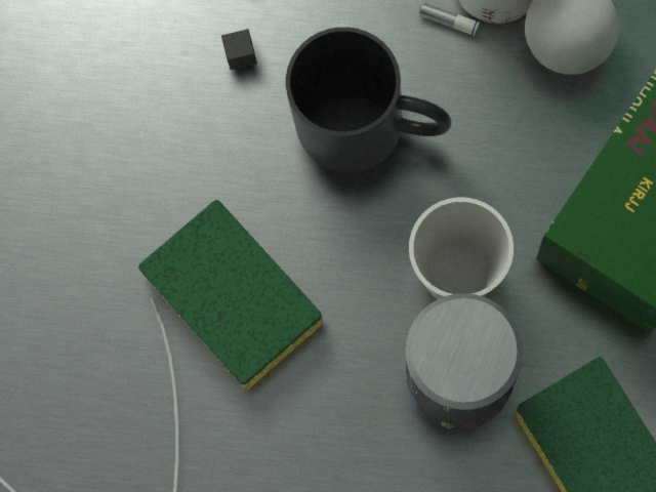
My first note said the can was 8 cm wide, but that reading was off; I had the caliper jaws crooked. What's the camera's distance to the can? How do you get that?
Actual size ≈ 7.2 cm
Endpoints: (406, 361), (521, 361)
Size in the image = 521 - 406 = 115 px
Focal length ≈ 1570 px
Depth = focal length · actual size / size in the image = 1570 · 7.2 / 115 = 98.3 cm
